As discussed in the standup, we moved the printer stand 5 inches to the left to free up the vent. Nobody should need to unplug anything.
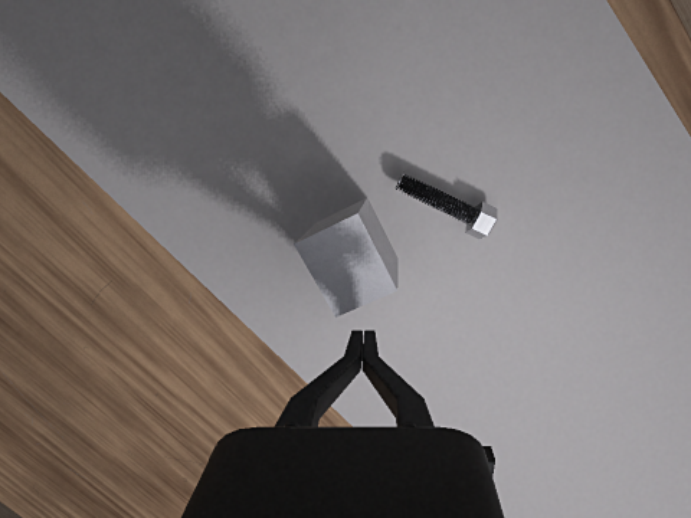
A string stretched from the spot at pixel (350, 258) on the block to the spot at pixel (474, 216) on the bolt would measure 2.7 inches.
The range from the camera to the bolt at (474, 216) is 7 inches.
